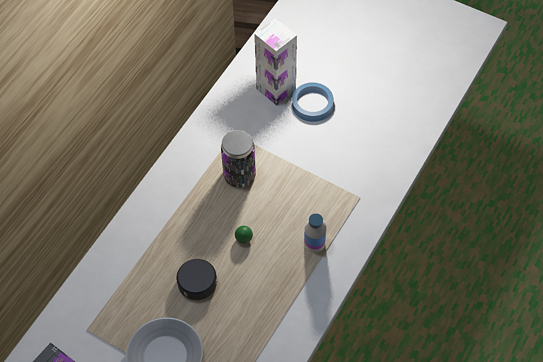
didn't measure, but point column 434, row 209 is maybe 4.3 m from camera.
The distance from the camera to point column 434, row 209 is 3.21 m.
